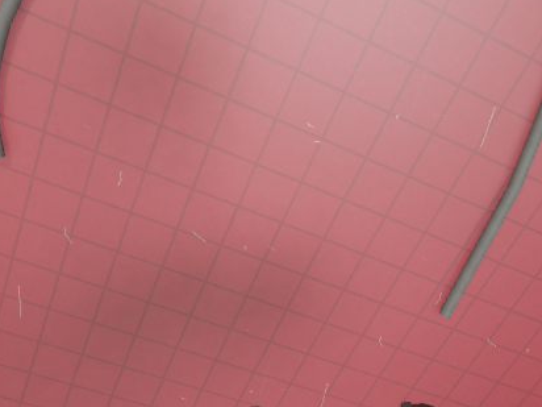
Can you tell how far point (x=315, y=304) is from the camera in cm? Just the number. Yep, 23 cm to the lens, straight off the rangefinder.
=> 23
